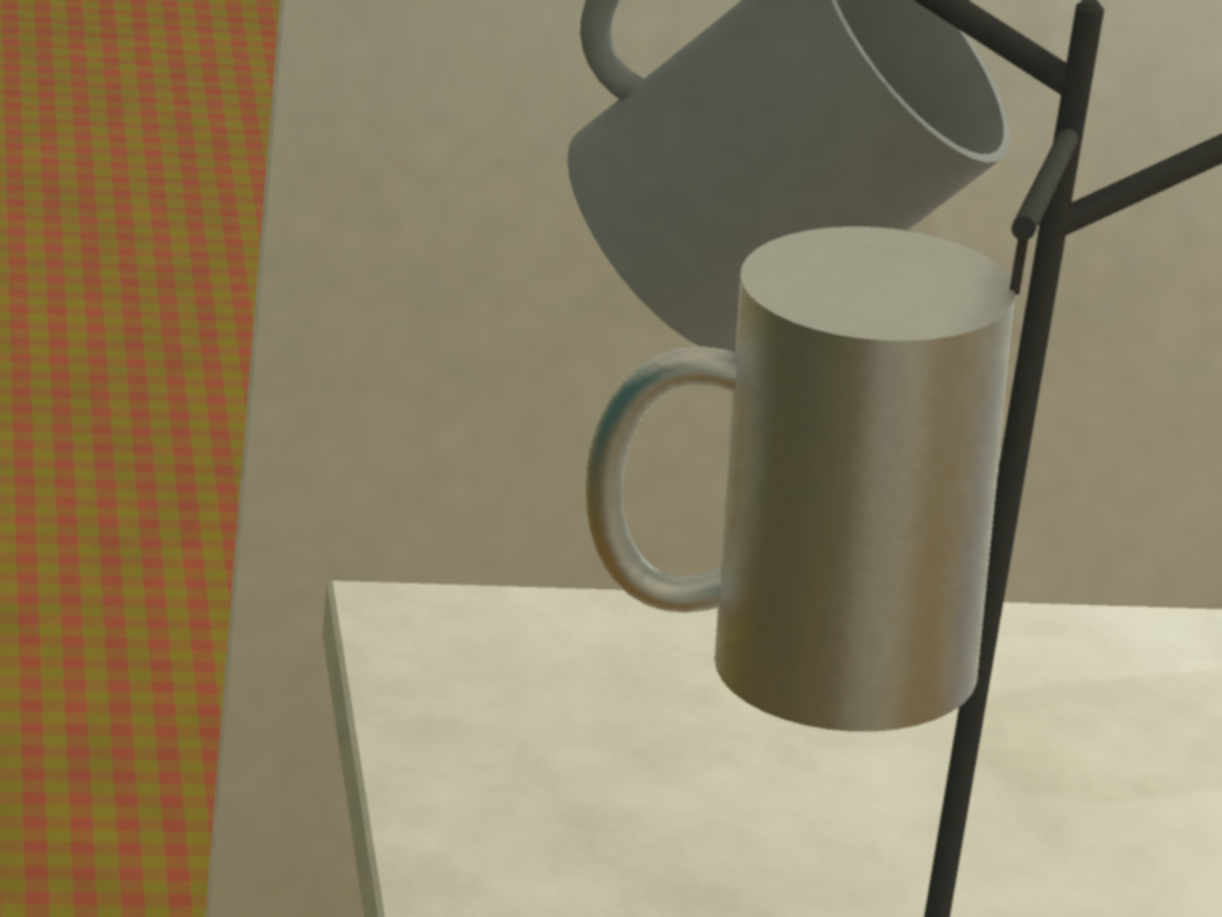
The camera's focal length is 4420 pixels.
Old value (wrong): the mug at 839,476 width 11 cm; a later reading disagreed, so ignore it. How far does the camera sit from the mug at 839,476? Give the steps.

Actual size ≈ 10.5 cm
Endpoints: (589, 452), (994, 492)
Size in the image = sqrt((994 - 589)^2 + (492 - 452)^2) = 407 px
Distance from the camera = focal length * actual size / size in the image = 4420 * 10.5 / 407 = 114.0 cm
